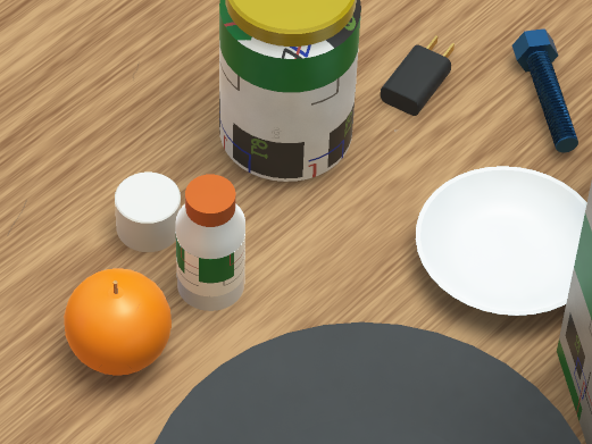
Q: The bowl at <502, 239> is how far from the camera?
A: 4.8 feet or so.
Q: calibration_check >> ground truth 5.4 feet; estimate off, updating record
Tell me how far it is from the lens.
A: The depth is 5.4 feet.
